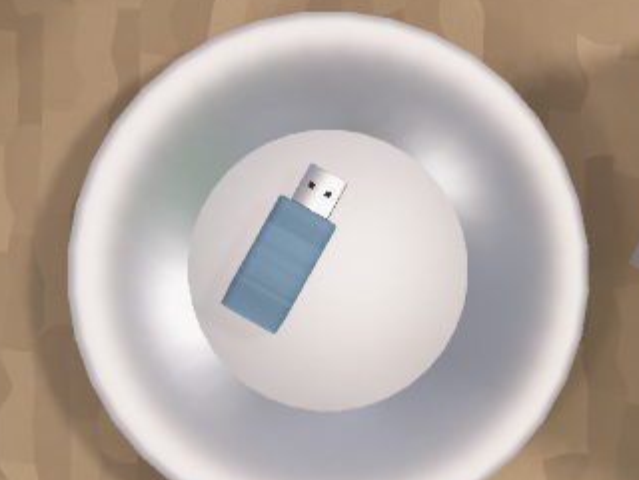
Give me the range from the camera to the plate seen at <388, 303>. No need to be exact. ~0.29 m
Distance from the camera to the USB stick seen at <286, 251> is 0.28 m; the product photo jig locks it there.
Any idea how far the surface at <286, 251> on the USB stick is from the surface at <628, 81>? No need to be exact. ~0.11 m
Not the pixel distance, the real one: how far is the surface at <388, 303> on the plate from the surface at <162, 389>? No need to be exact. ~0.07 m
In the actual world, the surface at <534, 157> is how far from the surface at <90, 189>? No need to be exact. ~0.12 m
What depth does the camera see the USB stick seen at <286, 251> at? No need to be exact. 0.28 m
